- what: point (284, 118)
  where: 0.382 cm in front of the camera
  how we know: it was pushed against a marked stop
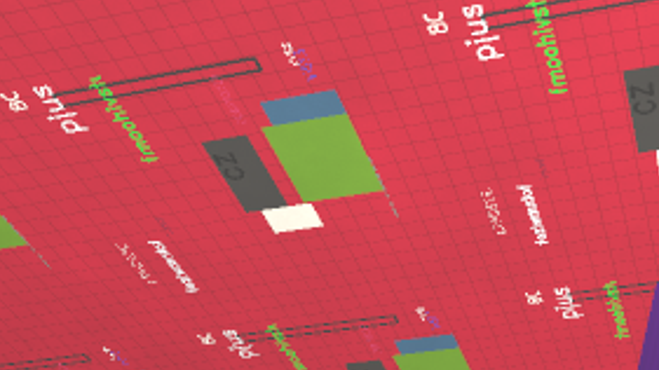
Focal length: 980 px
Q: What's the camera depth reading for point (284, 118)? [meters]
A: I think there's been a mix-up: it looks like 0.382 meters, not 0.382 cm.
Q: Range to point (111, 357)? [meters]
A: I'd say 0.529 meters.
